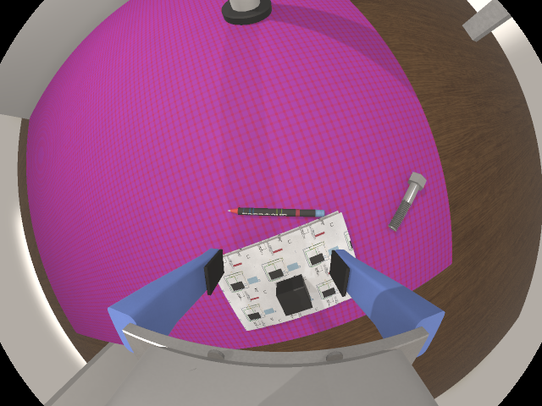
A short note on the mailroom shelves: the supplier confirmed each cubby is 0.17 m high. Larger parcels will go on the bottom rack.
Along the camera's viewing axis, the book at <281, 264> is 0.235 m out.
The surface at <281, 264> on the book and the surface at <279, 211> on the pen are 0.068 m apart.
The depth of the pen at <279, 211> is 0.237 m.
